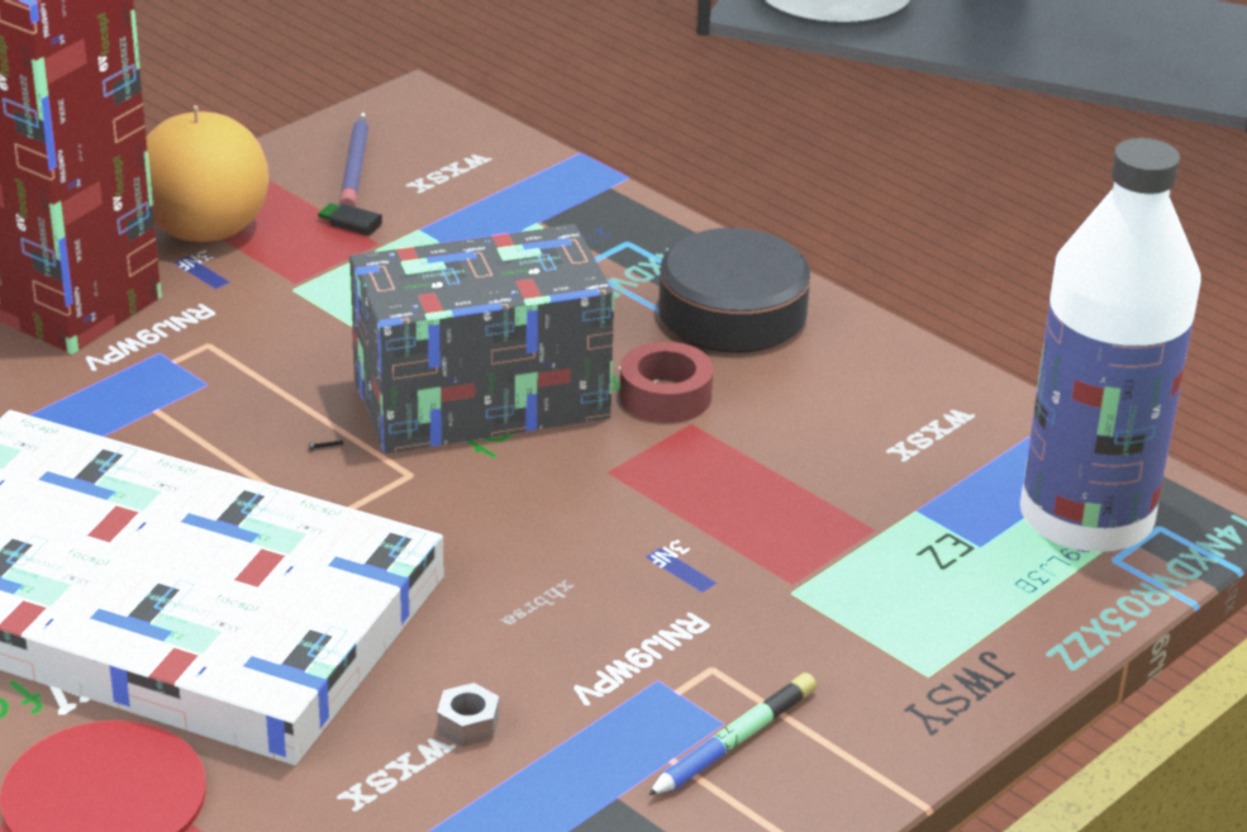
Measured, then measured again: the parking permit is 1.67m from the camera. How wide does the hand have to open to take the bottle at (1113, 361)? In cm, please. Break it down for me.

Depth ≈ 126.5 cm
Opposite edges: (1046, 333), (1185, 355)
Size in the image = √((1185 - 1046)² + (355 - 333)²) = 141 px
Focal length ≈ 2600 px
Actual size = depth · size in the image / focal length = 126.5 · 141 / 2600 = 6.9 cm
